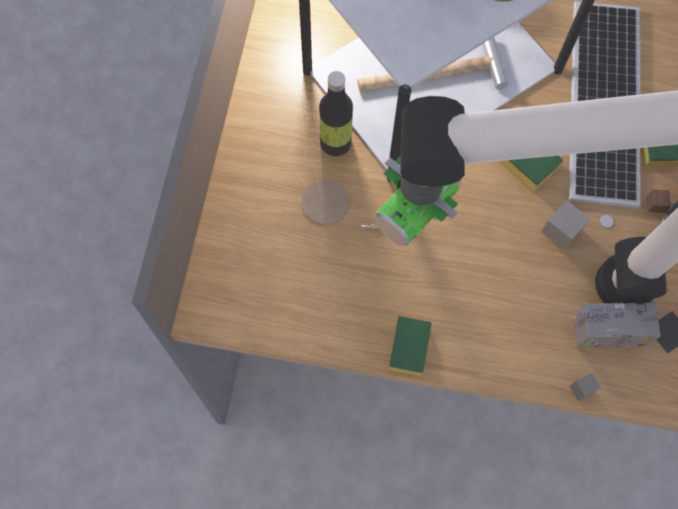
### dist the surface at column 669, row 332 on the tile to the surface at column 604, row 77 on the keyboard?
The direct distance between the surface at column 669, row 332 on the tile and the surface at column 604, row 77 on the keyboard works out to 510 mm.

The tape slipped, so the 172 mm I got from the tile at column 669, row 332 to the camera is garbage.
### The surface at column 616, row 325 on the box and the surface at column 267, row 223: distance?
The surface at column 616, row 325 on the box and the surface at column 267, row 223 are 641 mm apart.

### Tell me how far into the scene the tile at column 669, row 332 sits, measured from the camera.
The depth of the tile at column 669, row 332 is 1602 mm.

